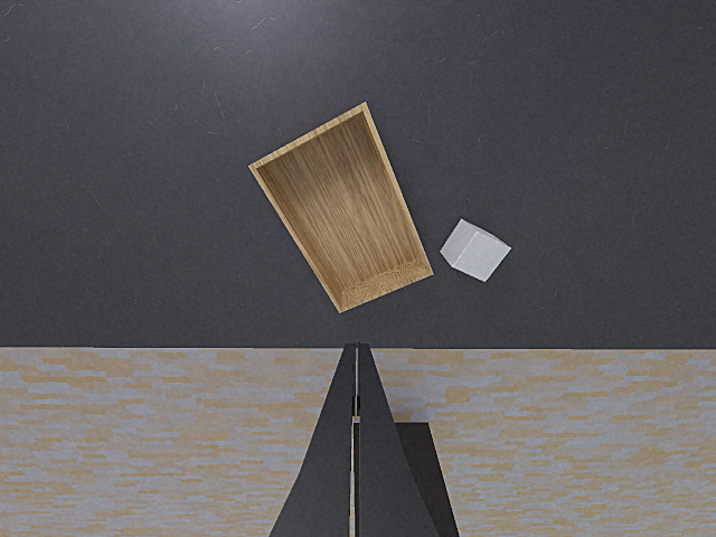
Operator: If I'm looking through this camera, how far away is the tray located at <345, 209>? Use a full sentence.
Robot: The camera is separated from the tray located at <345, 209> by 32.3 centimeters.
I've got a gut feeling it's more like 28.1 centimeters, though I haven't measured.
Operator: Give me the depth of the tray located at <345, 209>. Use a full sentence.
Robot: Measured from the camera, the tray located at <345, 209> is 32.3 centimeters away.
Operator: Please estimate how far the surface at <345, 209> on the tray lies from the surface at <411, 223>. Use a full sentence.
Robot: Going straight from the surface at <345, 209> on the tray to the surface at <411, 223> covers 8.3 centimeters.
